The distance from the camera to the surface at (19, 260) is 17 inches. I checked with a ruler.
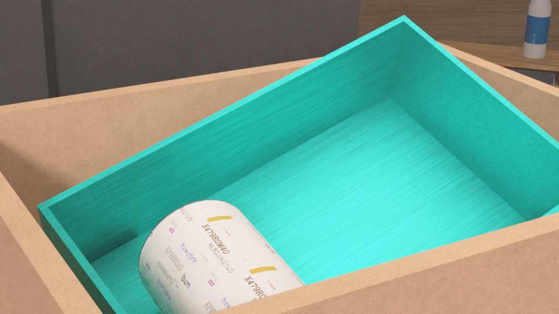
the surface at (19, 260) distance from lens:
17 inches
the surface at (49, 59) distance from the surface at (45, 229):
11.3 inches
